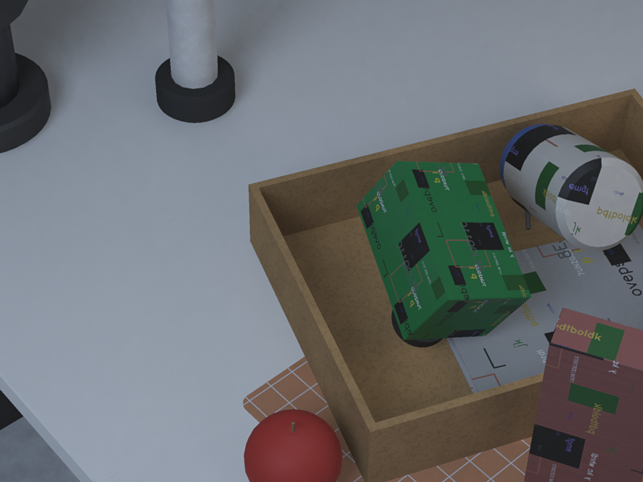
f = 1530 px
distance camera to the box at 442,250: 127.4 centimetres
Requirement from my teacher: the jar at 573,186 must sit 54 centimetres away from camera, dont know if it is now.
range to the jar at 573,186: 133.1 centimetres
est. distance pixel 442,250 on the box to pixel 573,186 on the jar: 14.2 centimetres
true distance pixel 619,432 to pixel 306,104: 56.4 centimetres
